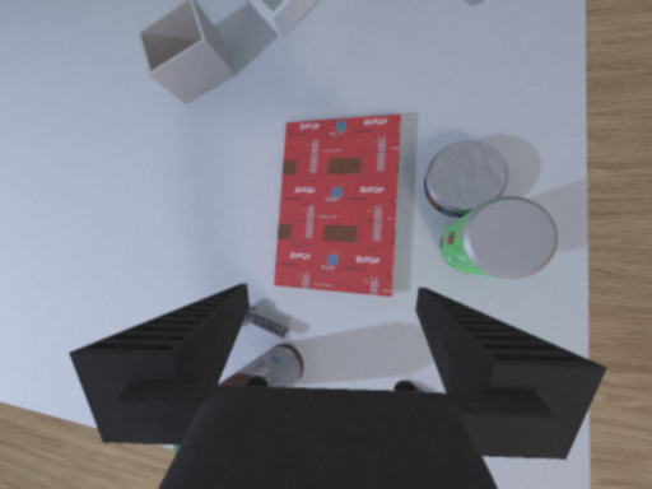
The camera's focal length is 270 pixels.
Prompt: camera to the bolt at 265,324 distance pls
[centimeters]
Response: 36 cm

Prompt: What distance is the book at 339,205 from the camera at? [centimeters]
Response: 35 cm

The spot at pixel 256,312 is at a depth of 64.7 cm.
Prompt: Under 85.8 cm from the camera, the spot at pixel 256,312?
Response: Yes

